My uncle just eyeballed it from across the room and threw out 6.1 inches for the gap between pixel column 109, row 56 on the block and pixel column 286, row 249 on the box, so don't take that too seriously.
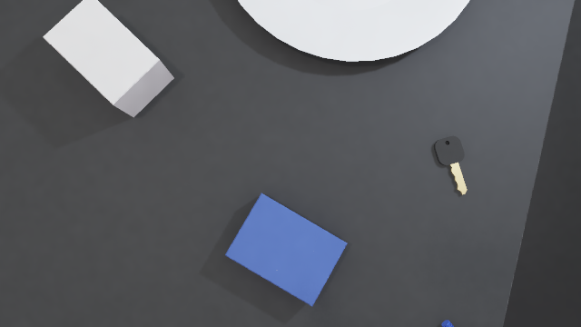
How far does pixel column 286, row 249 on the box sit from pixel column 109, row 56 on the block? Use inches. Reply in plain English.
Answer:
Just about 8.2 inches.
